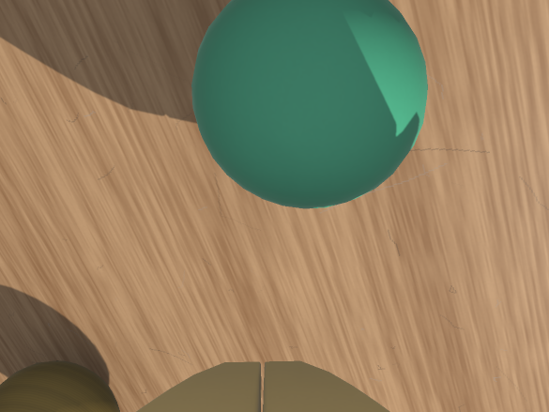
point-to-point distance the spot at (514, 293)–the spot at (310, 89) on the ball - 90 mm
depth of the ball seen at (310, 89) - 107 mm
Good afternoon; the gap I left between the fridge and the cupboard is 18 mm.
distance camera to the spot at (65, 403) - 192 mm
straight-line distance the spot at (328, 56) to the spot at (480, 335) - 101 mm
